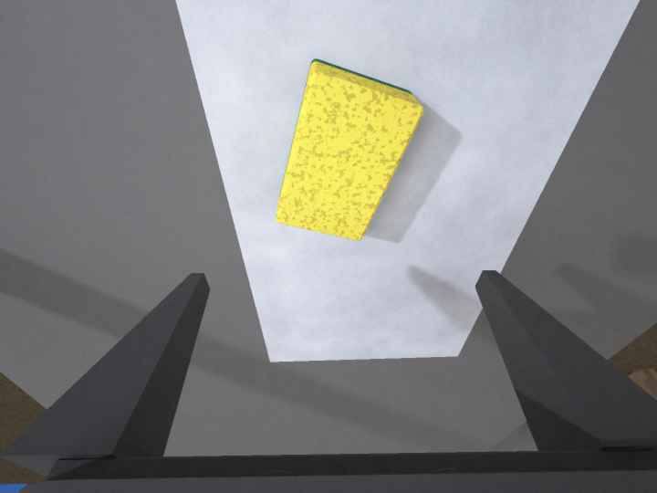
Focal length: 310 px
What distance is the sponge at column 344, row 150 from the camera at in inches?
6.3 inches
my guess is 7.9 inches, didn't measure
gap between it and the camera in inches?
6.3 inches
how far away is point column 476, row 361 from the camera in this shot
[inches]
14.5 inches
